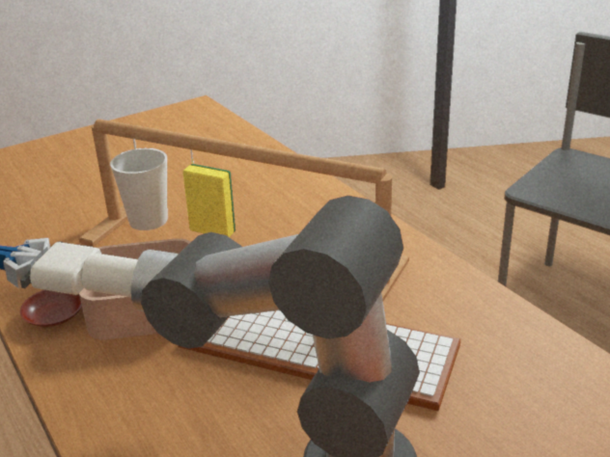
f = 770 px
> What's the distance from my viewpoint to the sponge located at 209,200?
118.9 centimeters
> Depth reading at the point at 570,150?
255.1 centimeters
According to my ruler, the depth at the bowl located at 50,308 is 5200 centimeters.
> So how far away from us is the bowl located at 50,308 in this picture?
I think there's been a mix-up: it looks like 113.5 centimeters, not 5200 centimeters.
